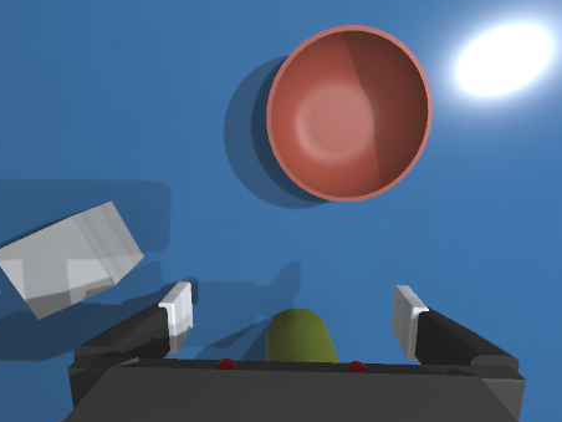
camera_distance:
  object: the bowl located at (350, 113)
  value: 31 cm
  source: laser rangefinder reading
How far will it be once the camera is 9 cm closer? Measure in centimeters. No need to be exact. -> 22 cm
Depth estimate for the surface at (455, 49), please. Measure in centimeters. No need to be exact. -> 31 cm
